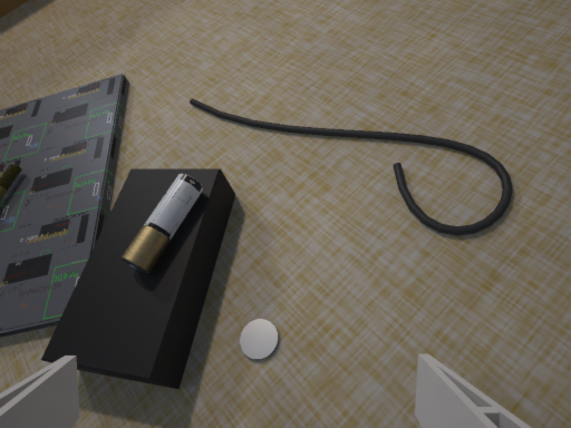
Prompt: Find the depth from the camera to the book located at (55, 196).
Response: 25.1 cm

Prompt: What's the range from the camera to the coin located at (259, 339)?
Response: 17.8 cm

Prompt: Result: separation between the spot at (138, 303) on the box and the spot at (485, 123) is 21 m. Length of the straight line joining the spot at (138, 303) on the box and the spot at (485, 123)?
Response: About 20.6 cm, going by the photo. Is 21 m a typo?

